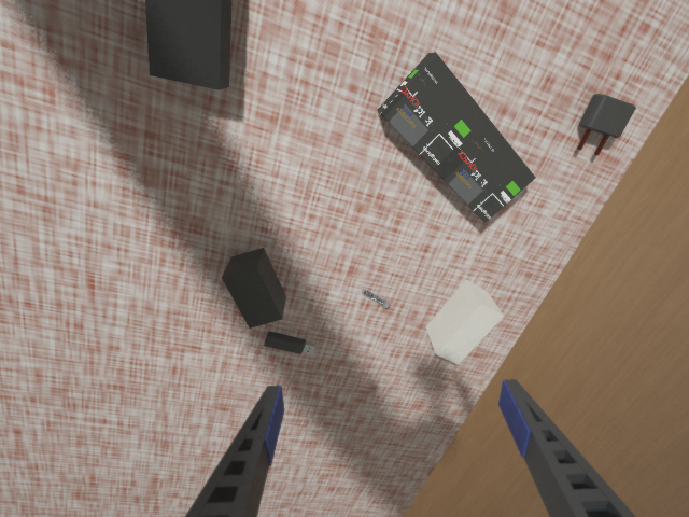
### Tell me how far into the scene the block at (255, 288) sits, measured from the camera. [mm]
335 millimetres

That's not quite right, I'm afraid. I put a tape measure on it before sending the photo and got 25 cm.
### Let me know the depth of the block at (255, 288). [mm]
250 millimetres

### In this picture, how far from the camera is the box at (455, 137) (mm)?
217 millimetres

